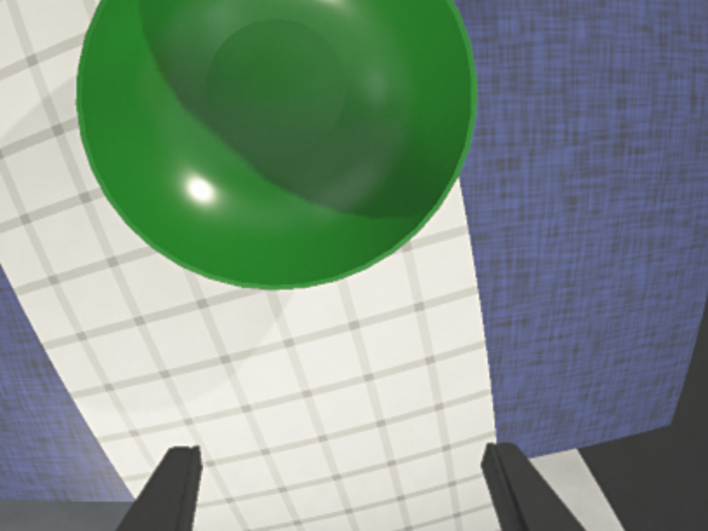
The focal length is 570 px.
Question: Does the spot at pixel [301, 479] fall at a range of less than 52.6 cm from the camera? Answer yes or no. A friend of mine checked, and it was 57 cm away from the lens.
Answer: No

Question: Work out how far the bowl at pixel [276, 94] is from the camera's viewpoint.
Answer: 40.2 cm

